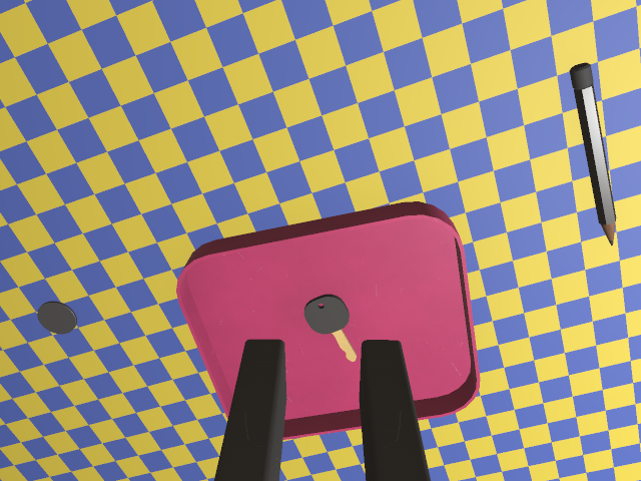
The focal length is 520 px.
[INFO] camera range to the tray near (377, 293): 32.6 cm
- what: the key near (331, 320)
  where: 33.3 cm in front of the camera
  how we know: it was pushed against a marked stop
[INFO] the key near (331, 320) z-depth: 33.3 cm
